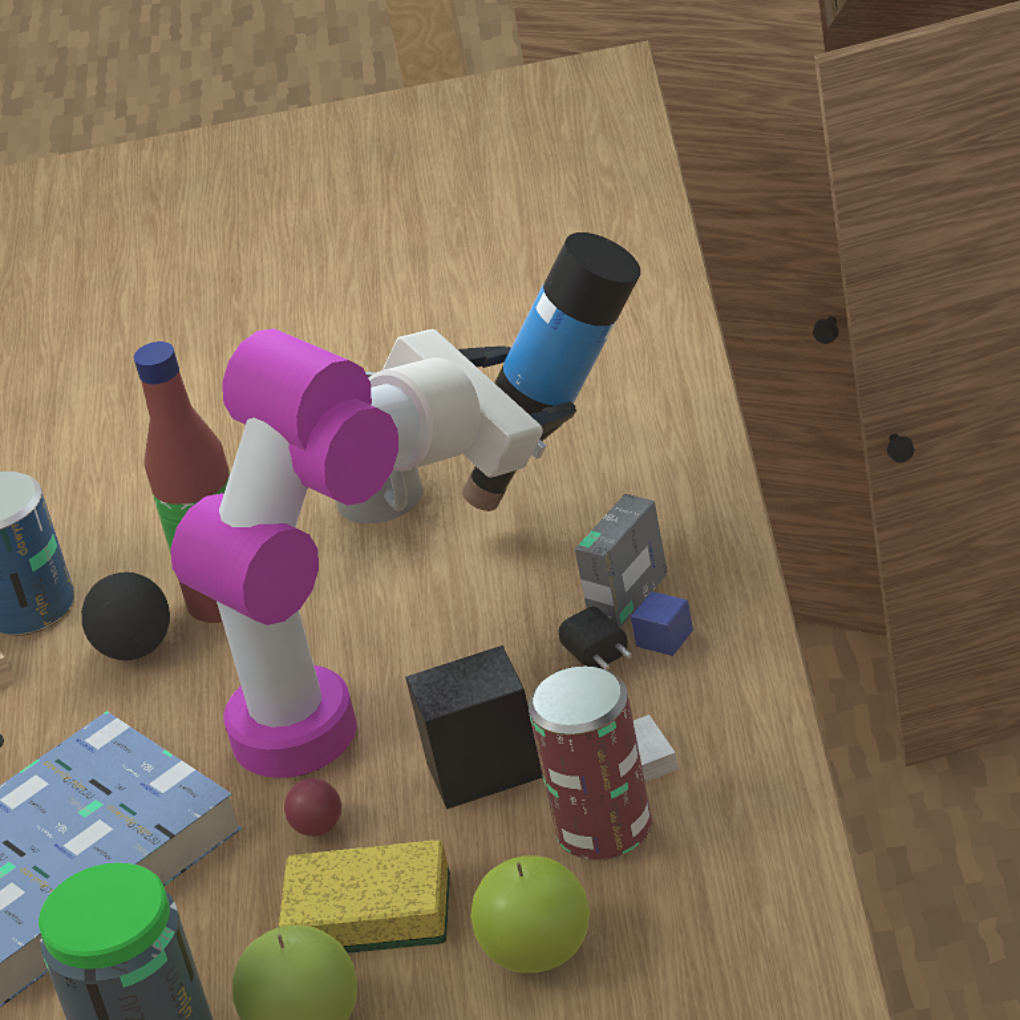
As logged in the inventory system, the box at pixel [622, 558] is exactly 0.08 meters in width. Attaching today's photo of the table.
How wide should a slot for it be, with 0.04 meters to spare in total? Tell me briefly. It works out to 0.12 meters.
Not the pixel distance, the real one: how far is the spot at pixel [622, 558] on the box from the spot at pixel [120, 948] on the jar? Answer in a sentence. In the real scene, the spot at pixel [622, 558] on the box and the spot at pixel [120, 948] on the jar are separated by 0.54 meters, point to point.
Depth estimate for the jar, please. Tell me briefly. The depth at the jar is 1.85 meters.
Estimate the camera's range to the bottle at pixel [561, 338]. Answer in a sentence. The depth at the bottle at pixel [561, 338] is 2.21 meters.
